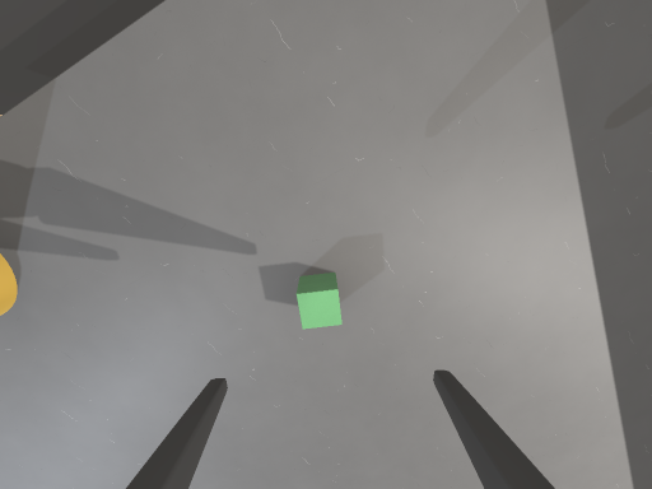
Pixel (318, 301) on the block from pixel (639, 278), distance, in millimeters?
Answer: 296 mm.
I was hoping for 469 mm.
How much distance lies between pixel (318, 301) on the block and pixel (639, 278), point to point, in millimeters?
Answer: 296 mm.
